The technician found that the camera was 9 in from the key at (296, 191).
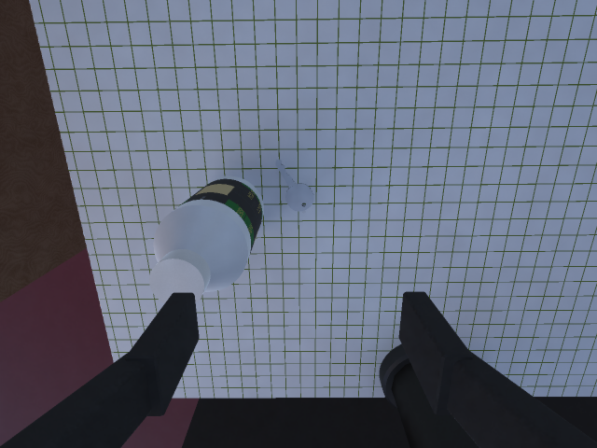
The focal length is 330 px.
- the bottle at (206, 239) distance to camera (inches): 6
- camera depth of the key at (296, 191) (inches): 9
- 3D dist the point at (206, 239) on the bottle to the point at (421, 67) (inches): 7
